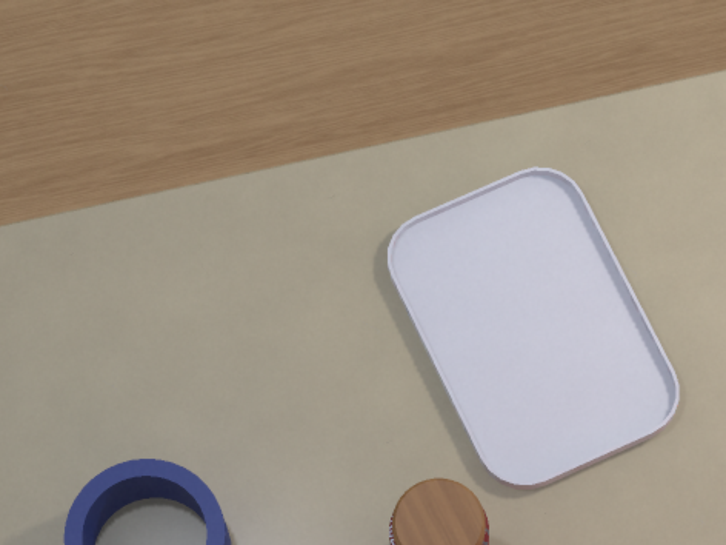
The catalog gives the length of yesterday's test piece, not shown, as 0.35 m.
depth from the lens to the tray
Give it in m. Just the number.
1.66
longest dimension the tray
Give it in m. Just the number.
0.2
